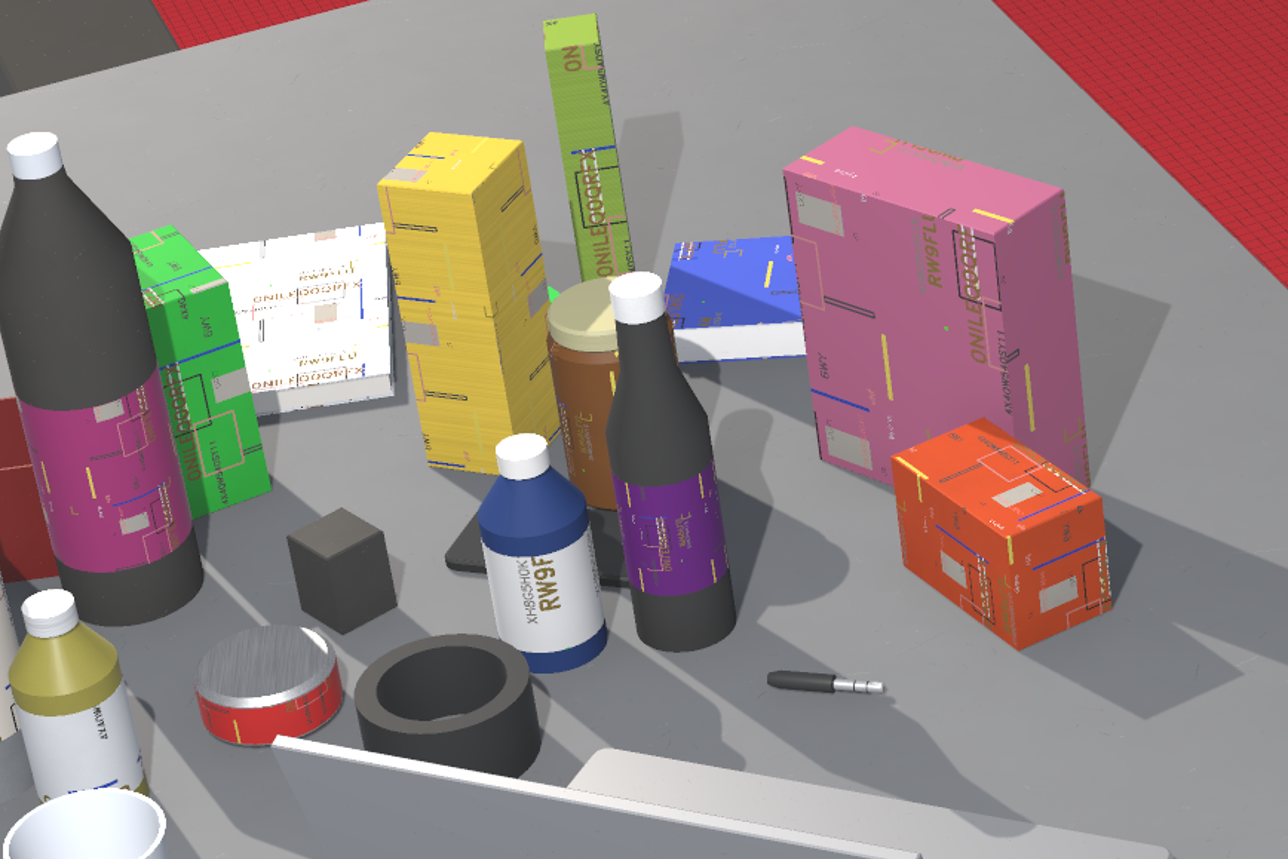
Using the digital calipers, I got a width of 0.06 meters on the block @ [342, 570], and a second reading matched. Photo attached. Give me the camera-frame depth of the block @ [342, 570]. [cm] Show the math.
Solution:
Physical size ≈ 6.0 cm (given)
Edge pixels: (295, 580), (388, 561)
Size in the image = √((388 - 295)² + (580 - 561)²) = 95 px
Focal length ≈ 4380 px
Depth = focal length × physical size / size in the image = 4380 × 6.0 / 95 = 276.6 cm
